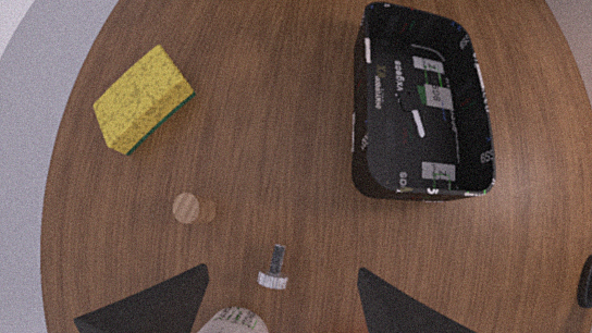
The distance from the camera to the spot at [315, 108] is 0.227 metres.
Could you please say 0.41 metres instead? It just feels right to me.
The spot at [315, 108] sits 0.227 metres from the camera.
